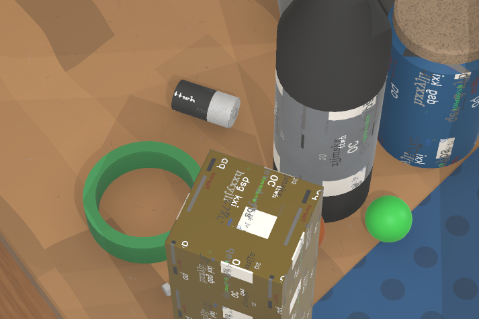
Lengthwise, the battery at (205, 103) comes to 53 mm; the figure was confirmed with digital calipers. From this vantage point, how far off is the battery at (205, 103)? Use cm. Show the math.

True size = 5.3 cm (as stated)
Endpoints: (174, 93), (237, 114)
Size in pixels = sqrt((237 - 174)**2 + (114 - 93)**2) = 66 px
Focal length ~ 1230 px
Depth = focal length * true size / size in pixels = 1230 * 5.3 / 66 = 98.8 cm
